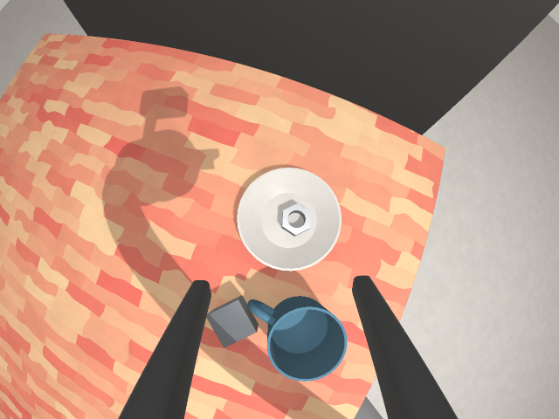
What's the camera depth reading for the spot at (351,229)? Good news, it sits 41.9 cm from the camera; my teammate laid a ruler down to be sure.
Seen from the camera, the spot at (351,229) lies at a depth of 41.9 cm.
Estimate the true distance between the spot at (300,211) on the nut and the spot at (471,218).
A string stretched from the spot at (300,211) on the nut to the spot at (471,218) would measure 132.7 cm.
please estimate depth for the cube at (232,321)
In camera coordinates, the cube at (232,321) has a depth of 33.9 cm.
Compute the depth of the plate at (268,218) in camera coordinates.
The camera is separated from the plate at (268,218) by 41.4 cm.
